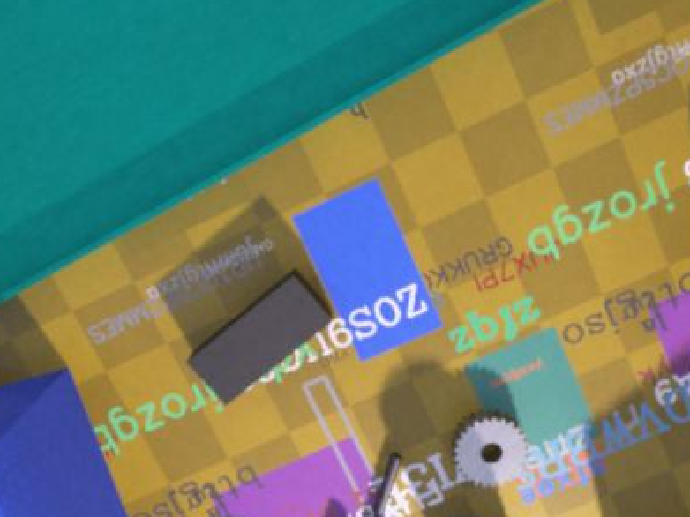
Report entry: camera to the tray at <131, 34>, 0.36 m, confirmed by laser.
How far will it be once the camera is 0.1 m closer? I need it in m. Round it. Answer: It works out to 0.26 m.
